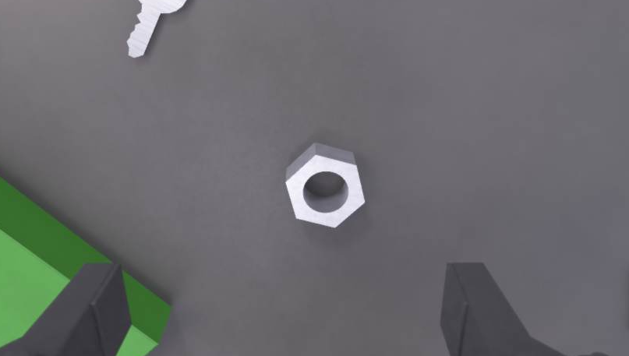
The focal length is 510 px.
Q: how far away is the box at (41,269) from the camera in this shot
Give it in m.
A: 0.227
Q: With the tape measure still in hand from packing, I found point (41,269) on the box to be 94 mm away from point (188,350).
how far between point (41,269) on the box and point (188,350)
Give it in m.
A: 0.094
